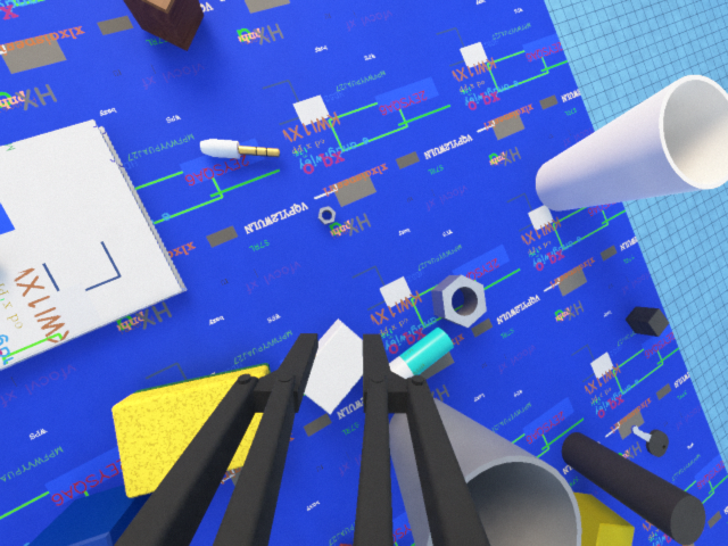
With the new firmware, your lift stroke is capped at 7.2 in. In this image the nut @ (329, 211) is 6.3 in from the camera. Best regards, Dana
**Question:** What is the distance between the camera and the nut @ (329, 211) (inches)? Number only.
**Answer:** 6.3

